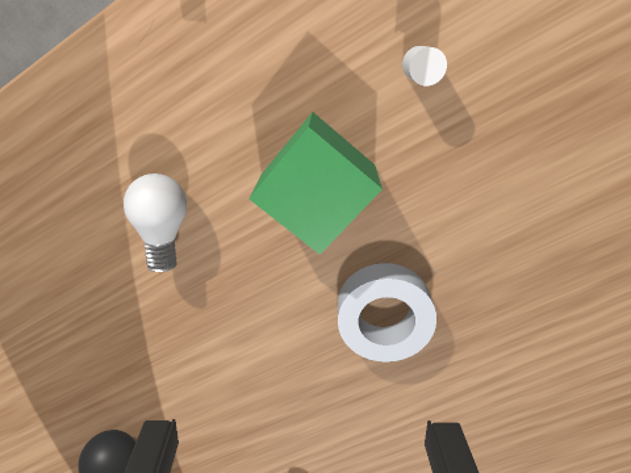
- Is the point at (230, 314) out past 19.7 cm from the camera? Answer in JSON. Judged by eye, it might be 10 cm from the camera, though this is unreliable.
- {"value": true}
